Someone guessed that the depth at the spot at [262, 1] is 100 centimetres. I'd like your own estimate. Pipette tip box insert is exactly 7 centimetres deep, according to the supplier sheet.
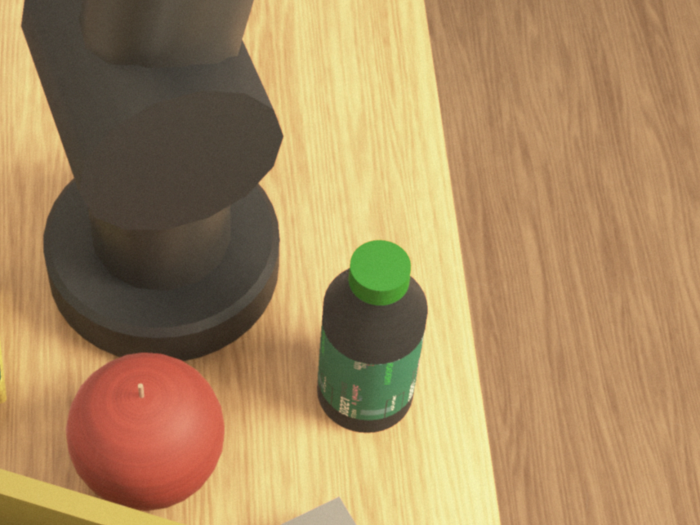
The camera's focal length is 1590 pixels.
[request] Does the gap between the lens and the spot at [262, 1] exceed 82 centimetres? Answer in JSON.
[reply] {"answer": true}
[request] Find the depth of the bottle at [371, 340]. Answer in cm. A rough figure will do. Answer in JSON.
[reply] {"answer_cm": 79}
